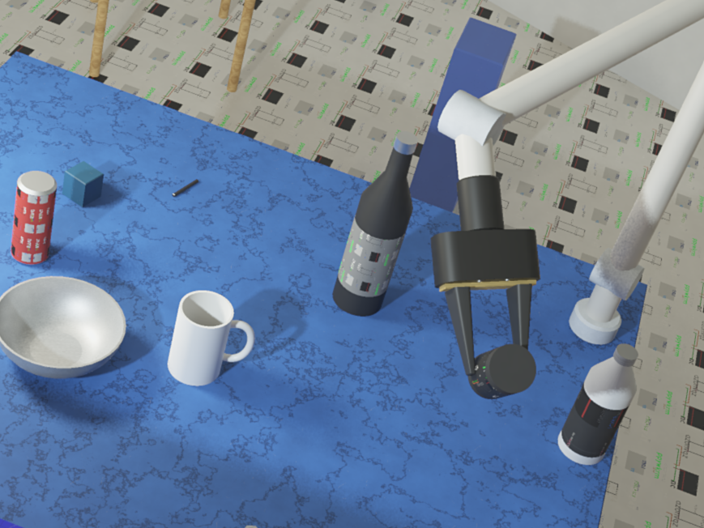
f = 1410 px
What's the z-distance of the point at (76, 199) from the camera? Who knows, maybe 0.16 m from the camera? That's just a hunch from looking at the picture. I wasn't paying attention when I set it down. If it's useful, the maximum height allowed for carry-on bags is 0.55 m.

2.11 m

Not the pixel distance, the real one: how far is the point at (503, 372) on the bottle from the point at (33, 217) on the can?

0.73 m

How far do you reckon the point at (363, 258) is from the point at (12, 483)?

0.59 m

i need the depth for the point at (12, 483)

1.71 m

